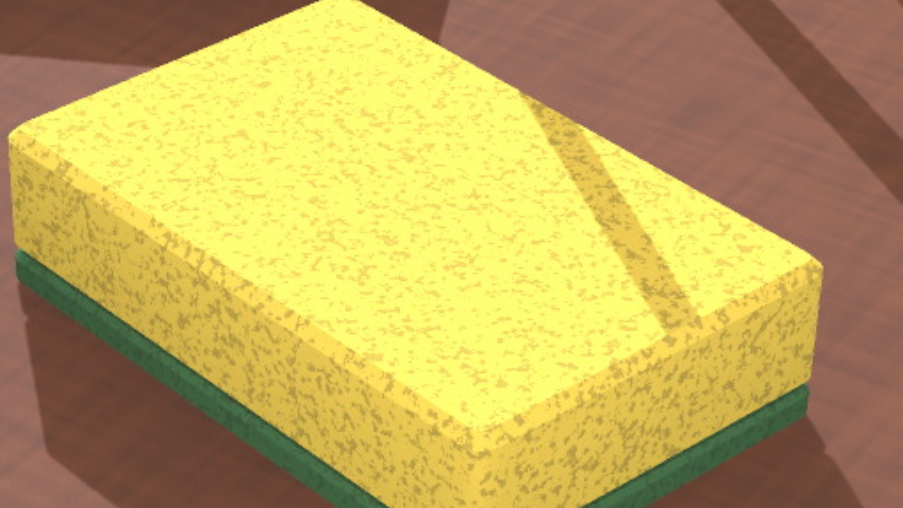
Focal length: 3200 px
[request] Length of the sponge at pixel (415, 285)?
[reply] around 122 mm
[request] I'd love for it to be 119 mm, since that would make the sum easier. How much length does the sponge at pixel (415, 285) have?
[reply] around 122 mm
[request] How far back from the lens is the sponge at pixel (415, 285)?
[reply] around 483 mm
